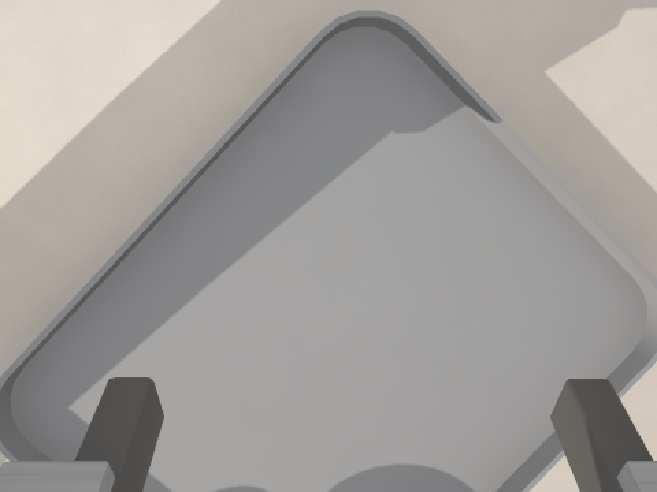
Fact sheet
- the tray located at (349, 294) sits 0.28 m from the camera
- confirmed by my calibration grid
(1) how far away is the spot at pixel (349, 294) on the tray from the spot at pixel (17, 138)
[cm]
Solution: 18.9
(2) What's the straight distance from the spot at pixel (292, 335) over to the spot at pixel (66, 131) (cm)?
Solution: 15.8
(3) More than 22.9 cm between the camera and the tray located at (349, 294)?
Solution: yes
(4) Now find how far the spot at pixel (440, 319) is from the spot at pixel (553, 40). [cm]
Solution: 16.3
